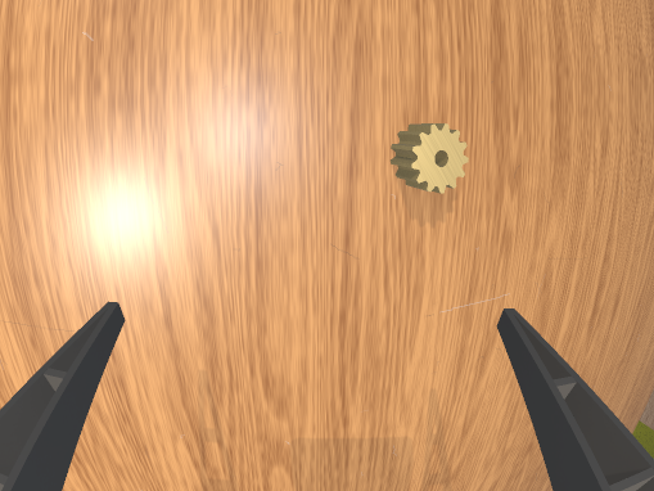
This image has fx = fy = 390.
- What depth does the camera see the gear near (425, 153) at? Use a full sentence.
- In camera coordinates, the gear near (425, 153) has a depth of 15.5 cm.
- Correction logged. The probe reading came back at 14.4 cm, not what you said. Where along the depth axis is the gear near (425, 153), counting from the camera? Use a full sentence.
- Measured from the camera, the gear near (425, 153) is 14.4 cm away.
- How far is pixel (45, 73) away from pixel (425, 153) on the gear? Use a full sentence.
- Measured point to point, pixel (425, 153) on the gear and pixel (45, 73) are 14.9 cm apart.
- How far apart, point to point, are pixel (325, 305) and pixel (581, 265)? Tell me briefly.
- Between pixel (325, 305) and pixel (581, 265), the distance is 18.3 cm.
